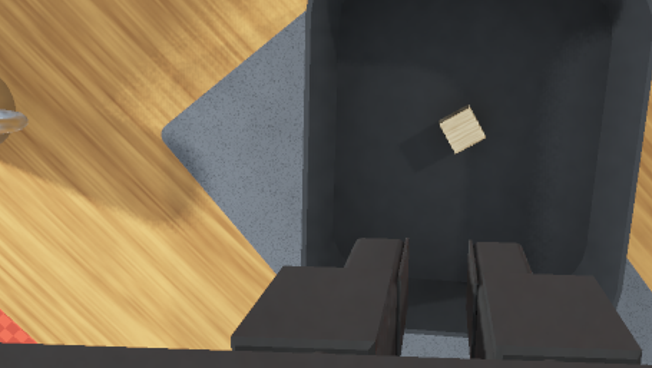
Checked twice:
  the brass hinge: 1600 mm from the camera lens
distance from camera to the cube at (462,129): 384 mm.
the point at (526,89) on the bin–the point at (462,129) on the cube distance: 59 mm.
